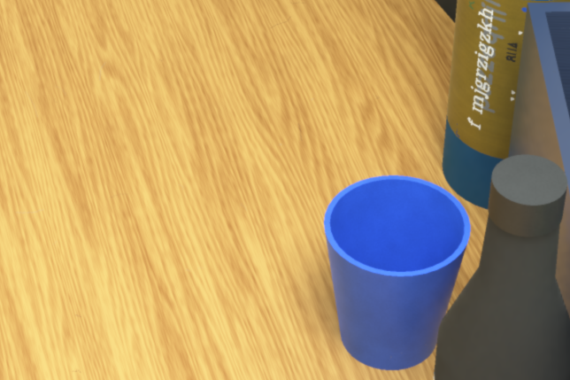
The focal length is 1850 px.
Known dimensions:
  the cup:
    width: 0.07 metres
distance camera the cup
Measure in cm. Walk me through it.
True span ≈ 7.0 cm (as stated)
Endpoints: (329, 252), (452, 290)
Span in pixels = √((452 - 329)² + (290 - 252)²) = 129 px
Depth = focal length × true span / span in pixels = 1850 × 7.0 / 129 = 100.4 cm
